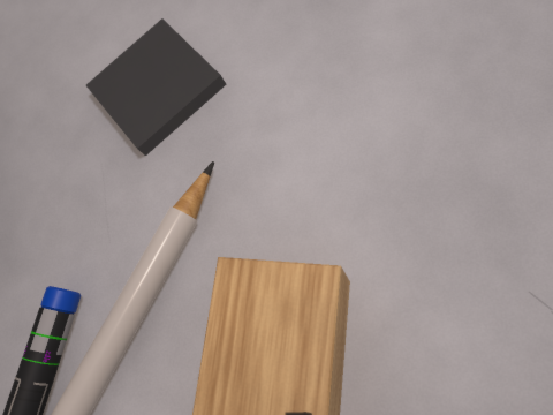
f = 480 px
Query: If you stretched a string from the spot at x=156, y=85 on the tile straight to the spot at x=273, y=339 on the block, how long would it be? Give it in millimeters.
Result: 141 millimetres
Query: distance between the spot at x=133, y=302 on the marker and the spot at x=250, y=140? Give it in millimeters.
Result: 88 millimetres
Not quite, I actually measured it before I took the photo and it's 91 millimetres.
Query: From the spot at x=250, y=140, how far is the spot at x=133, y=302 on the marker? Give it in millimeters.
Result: 91 millimetres
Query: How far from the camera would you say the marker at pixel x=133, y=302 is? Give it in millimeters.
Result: 203 millimetres
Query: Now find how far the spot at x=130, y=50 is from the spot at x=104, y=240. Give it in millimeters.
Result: 103 millimetres
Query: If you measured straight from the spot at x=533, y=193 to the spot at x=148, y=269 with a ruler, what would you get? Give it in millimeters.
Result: 160 millimetres
